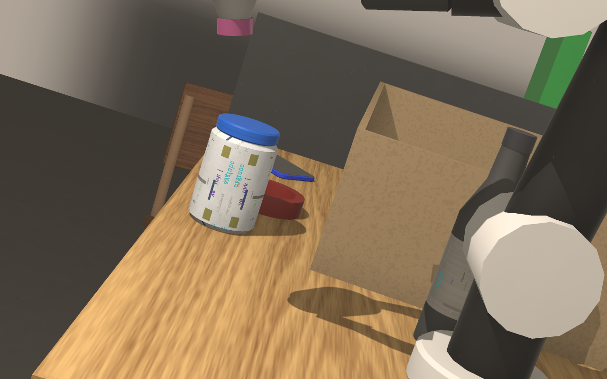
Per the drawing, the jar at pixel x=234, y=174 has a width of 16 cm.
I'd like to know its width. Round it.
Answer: 16 cm
